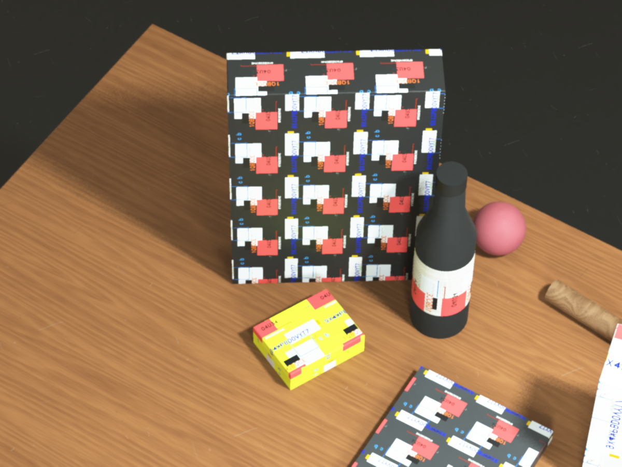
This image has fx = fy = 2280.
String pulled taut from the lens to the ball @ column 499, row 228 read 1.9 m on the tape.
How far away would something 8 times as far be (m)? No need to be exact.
15.2 m.
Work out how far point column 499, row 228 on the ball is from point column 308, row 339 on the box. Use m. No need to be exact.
Roughly 0.2 m.
